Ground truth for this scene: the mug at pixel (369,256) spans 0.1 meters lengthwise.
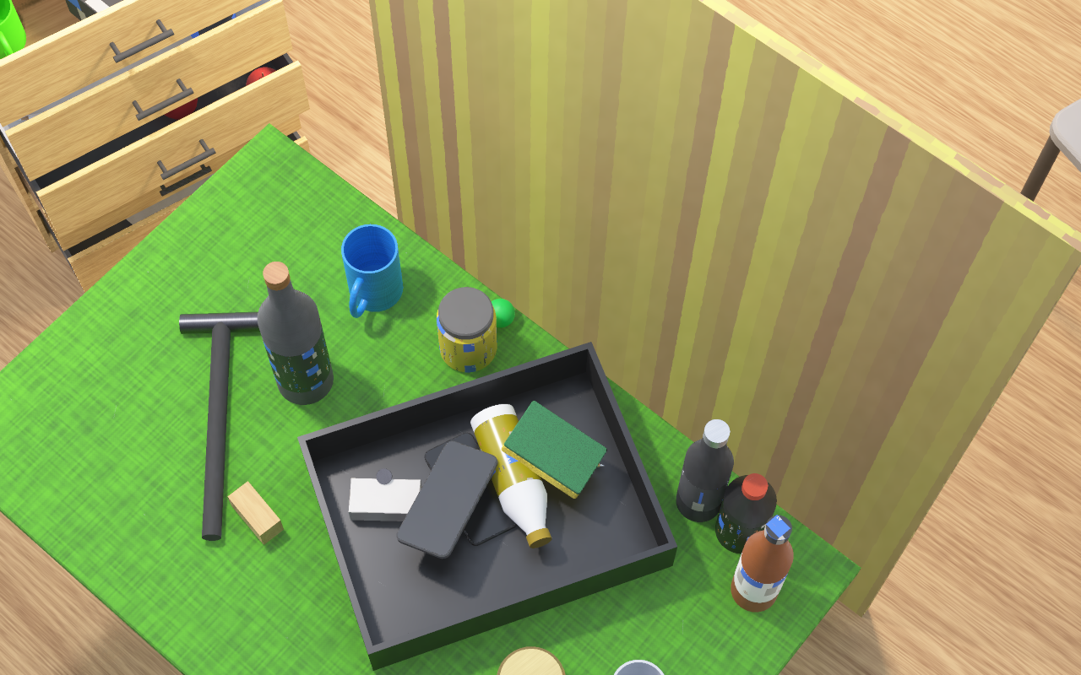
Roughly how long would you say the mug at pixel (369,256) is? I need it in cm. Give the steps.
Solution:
Physical span = 10.0 cm (your figure)
No estimate is needed, so the answer is 10.0 cm.
